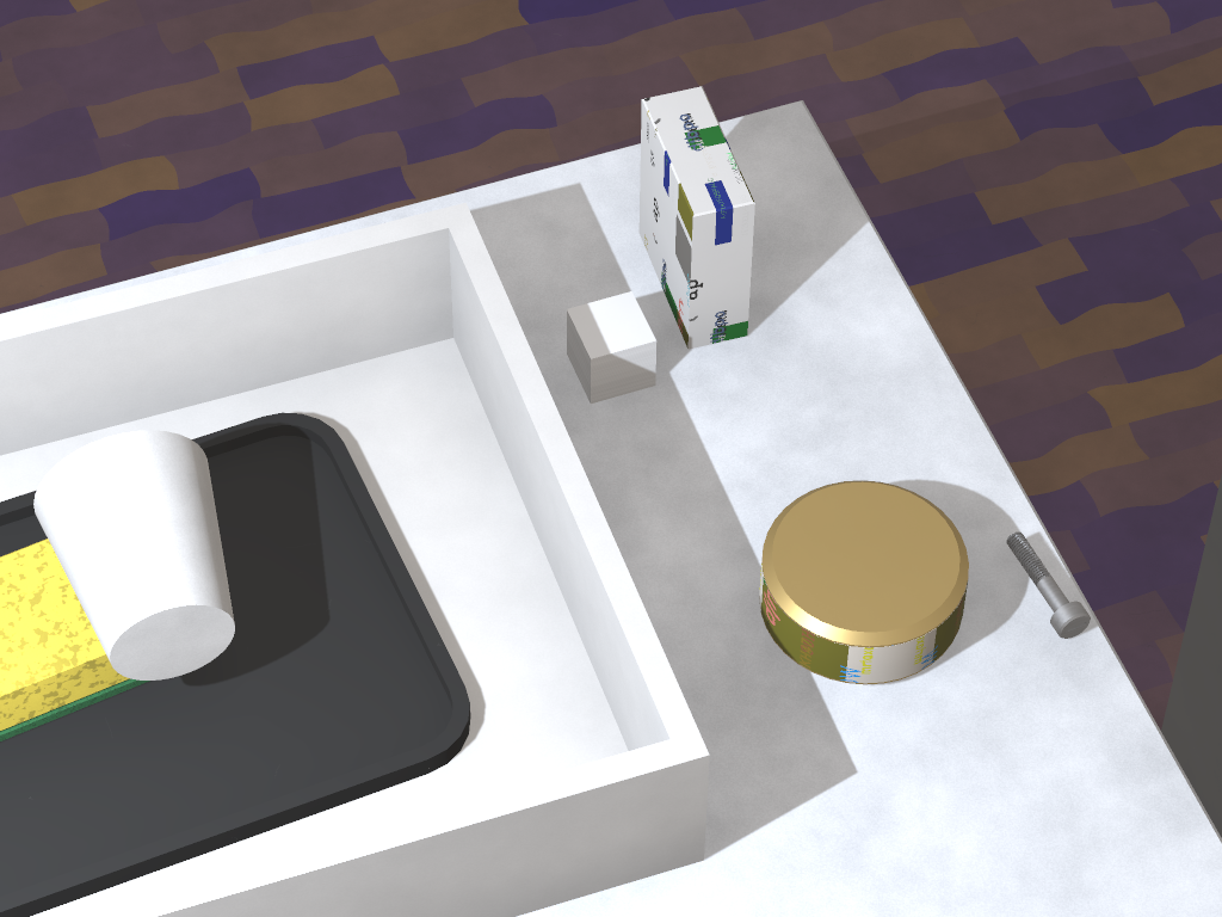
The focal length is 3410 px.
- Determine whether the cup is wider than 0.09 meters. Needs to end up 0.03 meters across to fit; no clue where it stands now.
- no
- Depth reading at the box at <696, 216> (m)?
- 1.44 meters
